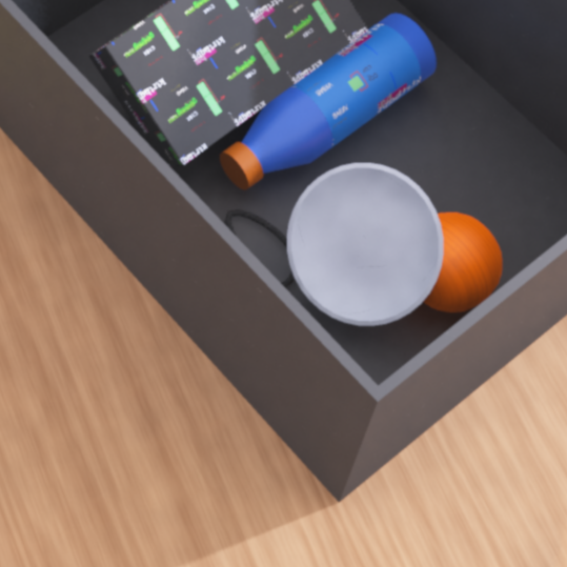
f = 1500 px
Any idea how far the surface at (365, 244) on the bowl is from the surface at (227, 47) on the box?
roughly 16.2 cm

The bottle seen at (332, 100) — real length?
roughly 16.9 cm

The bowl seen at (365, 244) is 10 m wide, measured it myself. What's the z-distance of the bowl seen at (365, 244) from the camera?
roughly 97.1 cm

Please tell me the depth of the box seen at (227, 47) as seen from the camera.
roughly 100.4 cm

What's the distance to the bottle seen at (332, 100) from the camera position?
roughly 101.2 cm

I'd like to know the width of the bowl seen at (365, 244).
About 10.2 cm, going by the photo. Is 10 m a typo?

